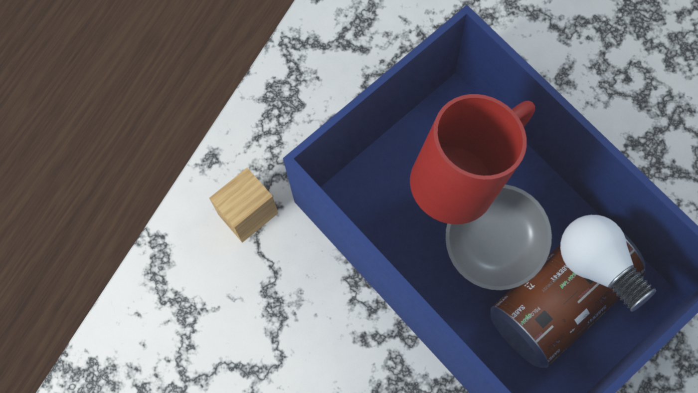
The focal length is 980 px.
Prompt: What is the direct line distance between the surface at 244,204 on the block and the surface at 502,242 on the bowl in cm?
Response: around 22 centimeters

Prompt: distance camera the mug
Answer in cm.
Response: around 80.6 centimeters

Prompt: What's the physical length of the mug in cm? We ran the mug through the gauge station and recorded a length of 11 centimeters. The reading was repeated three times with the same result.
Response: 11 centimeters

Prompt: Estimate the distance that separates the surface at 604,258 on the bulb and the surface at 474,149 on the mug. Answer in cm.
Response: around 14 centimeters

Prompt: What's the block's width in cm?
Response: around 4.6 centimeters

